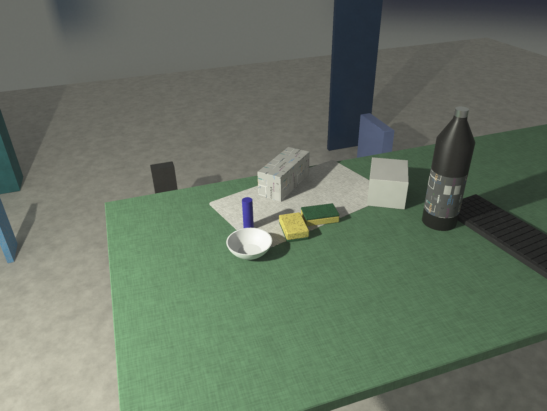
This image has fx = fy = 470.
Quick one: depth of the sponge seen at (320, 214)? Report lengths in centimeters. 123.7
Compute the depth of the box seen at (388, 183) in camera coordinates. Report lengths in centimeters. 126.6
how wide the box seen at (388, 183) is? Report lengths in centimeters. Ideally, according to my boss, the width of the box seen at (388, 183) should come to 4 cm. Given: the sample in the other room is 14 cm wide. 10.1
